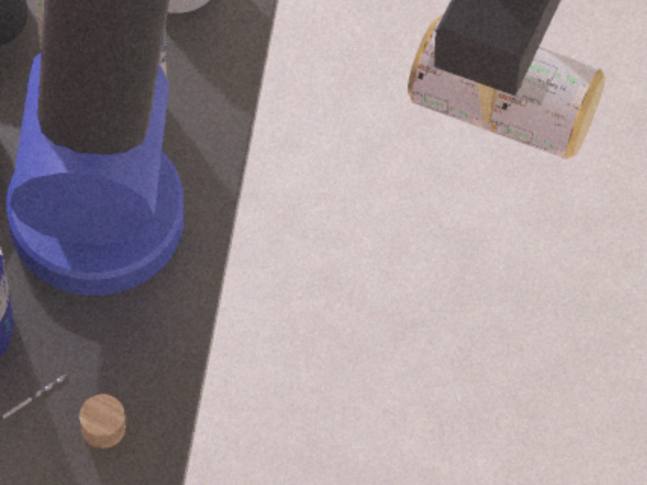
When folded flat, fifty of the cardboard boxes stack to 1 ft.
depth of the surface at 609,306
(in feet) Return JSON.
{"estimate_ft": 8}
